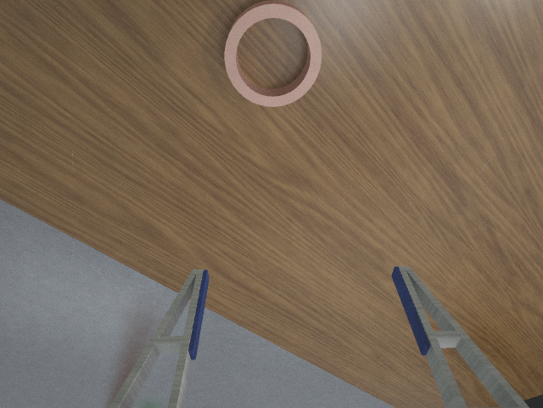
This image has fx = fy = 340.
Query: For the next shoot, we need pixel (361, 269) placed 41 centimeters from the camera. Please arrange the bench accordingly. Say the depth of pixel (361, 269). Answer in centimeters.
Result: The distance from the camera to pixel (361, 269) is 58.3 centimeters.
